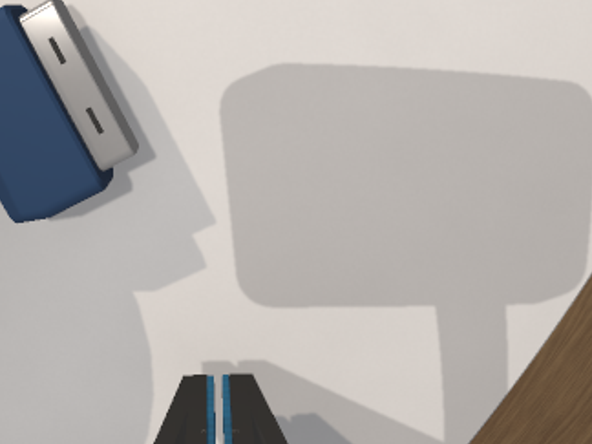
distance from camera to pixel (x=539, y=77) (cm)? About 11.8 centimetres.
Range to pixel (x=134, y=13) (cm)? About 10.7 centimetres.
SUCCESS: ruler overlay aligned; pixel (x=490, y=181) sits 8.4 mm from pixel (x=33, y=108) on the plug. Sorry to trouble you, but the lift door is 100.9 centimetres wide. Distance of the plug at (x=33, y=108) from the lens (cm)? About 9.7 centimetres.
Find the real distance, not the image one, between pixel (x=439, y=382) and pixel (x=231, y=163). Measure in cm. About 6.5 centimetres.
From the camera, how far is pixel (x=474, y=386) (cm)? About 13.8 centimetres.
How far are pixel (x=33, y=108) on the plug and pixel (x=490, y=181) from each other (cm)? 8.4 mm can't be right. It looks like about 8.4 centimetres.
